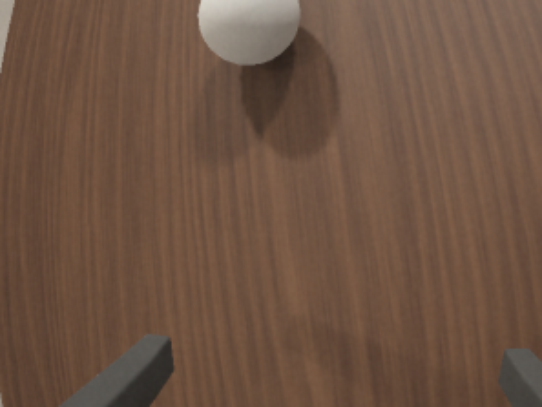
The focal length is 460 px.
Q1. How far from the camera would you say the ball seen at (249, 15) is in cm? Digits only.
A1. 15.4

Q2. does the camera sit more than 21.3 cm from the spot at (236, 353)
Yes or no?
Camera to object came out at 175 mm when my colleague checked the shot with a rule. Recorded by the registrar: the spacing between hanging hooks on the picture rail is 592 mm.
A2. No

